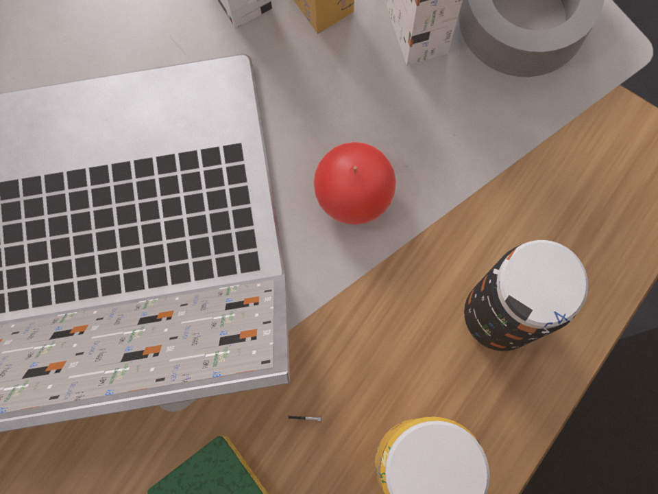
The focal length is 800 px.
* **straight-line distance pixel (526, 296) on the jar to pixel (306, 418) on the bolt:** 0.218 metres.
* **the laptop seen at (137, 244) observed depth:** 0.655 metres.
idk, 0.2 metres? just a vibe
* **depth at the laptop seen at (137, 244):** 0.655 metres.
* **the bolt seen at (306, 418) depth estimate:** 0.631 metres.
